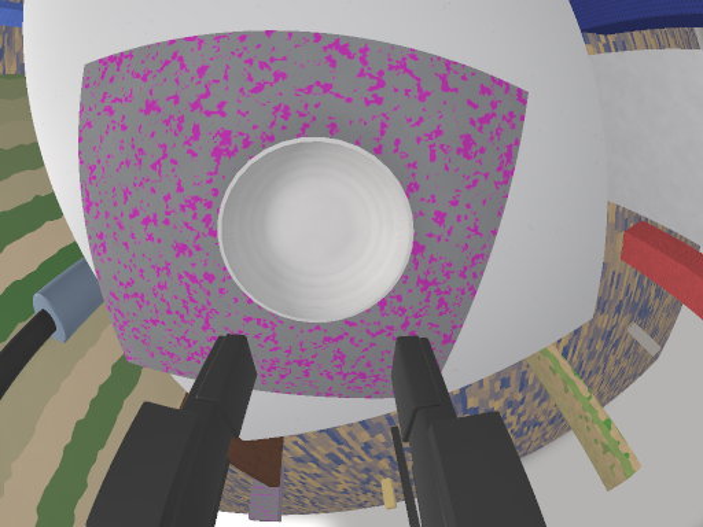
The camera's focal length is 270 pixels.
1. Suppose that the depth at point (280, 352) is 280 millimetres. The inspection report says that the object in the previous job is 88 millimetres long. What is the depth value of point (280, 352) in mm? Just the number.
280
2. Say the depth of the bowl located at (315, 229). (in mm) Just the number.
220
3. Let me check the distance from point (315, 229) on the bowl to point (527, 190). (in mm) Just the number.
205
